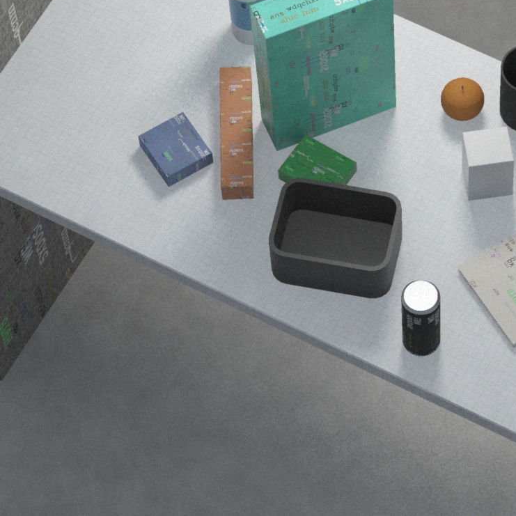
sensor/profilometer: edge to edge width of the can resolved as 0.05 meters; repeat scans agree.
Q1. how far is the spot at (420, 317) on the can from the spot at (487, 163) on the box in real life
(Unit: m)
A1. 0.26 meters.

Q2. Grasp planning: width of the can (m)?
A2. 0.05 meters.

